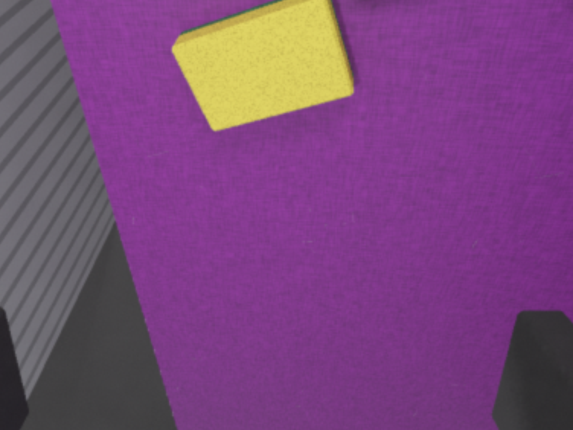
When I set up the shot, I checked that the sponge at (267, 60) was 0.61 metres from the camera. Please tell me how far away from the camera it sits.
0.61 metres
